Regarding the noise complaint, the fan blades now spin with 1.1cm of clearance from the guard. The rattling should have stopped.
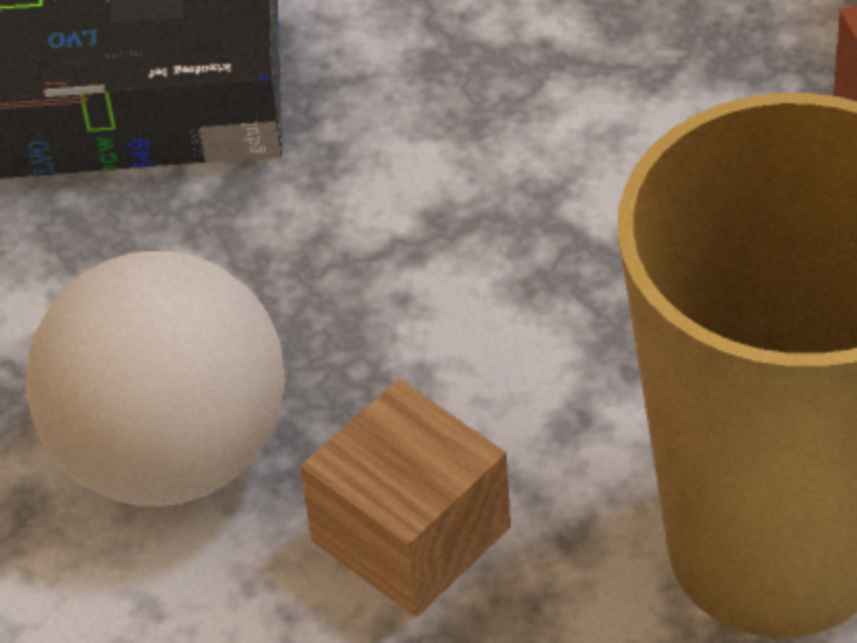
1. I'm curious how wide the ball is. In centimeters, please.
Edge to edge, the ball spans 5.5cm.
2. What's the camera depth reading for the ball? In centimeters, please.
The camera is separated from the ball by 58cm.
